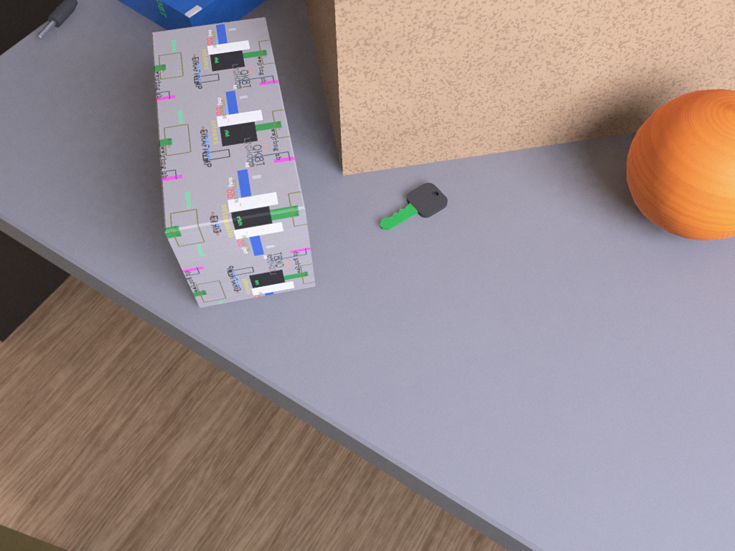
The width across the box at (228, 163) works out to 6.2cm.
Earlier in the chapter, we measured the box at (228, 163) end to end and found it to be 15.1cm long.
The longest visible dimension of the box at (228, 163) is 15.1cm.
